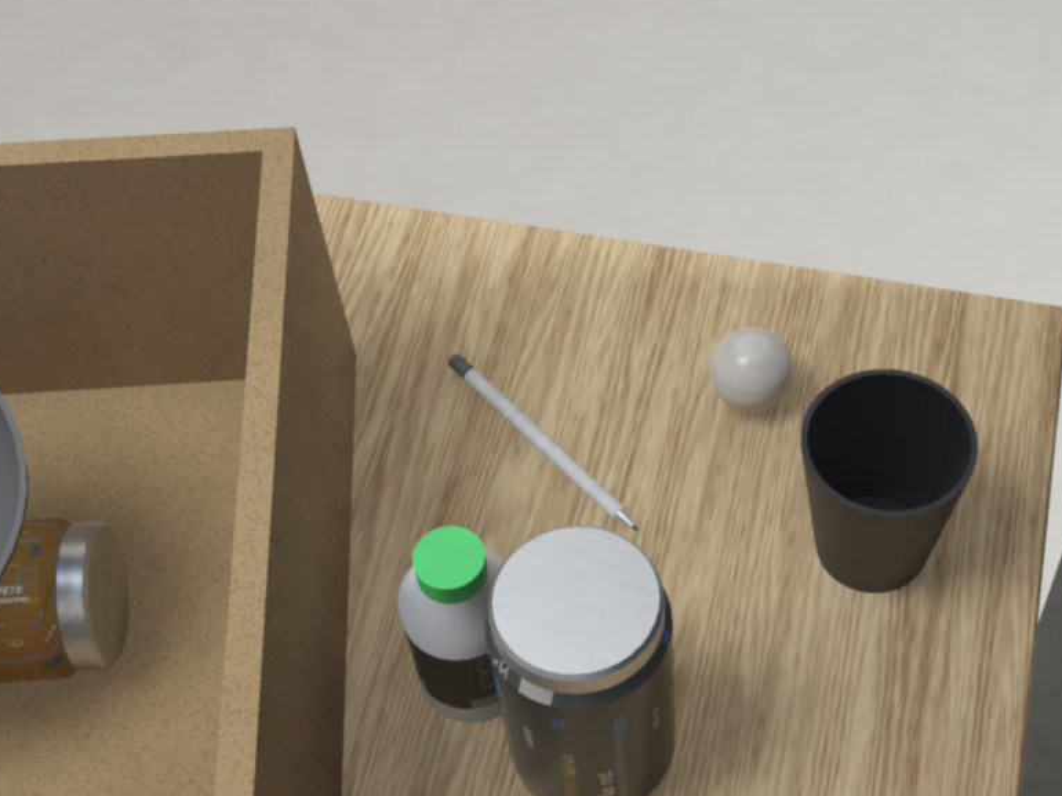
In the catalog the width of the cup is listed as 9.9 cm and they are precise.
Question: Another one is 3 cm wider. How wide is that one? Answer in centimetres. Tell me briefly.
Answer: Going by the figure you gave, it's 12.9 cm.

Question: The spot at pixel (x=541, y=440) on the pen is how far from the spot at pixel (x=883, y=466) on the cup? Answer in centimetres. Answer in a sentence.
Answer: Going straight from the spot at pixel (x=883, y=466) on the cup to the spot at pixel (x=541, y=440) on the pen covers 21.5 cm.

